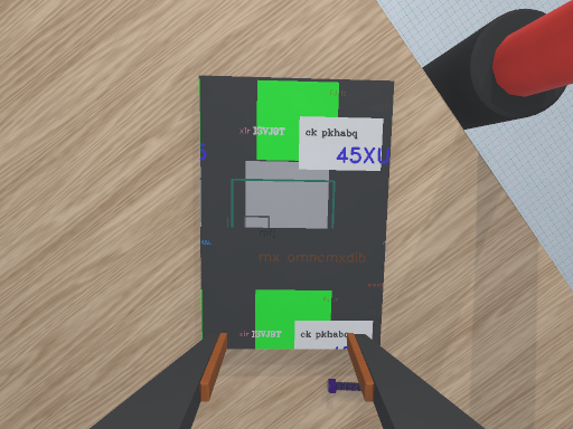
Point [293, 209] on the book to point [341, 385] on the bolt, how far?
They're about 18 centimeters apart.

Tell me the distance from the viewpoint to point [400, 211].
Close to 34.5 centimeters.

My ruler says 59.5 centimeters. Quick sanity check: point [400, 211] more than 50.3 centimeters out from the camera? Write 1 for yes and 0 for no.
1

